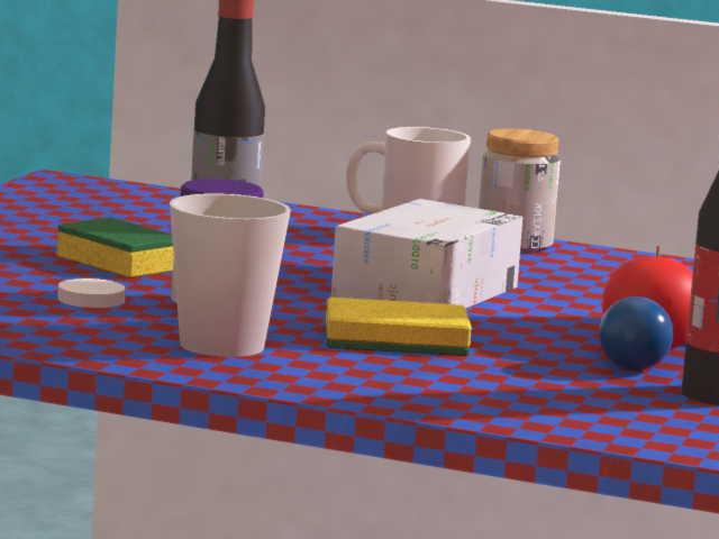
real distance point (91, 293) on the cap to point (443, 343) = 0.3 m
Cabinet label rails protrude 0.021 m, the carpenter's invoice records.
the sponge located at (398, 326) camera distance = 2.2 m
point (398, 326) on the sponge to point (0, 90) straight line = 3.5 m
